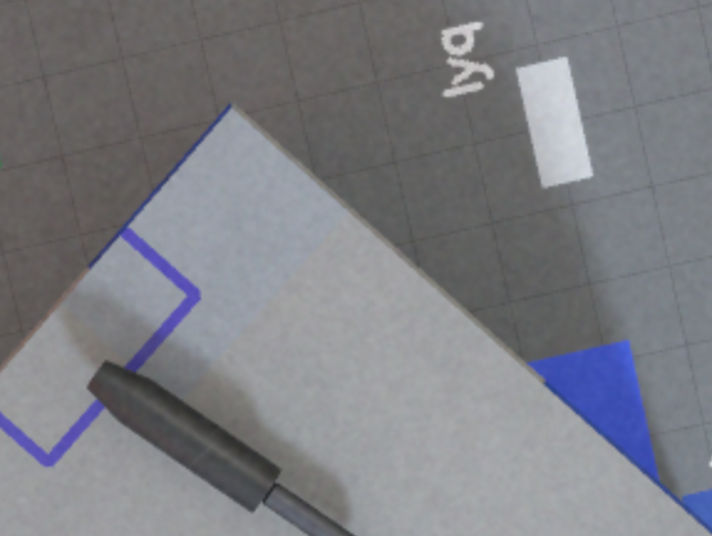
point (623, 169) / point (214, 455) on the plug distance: 4 inches
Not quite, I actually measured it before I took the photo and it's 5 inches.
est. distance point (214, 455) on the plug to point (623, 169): 5 inches
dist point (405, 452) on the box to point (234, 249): 2 inches
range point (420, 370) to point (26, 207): 4 inches
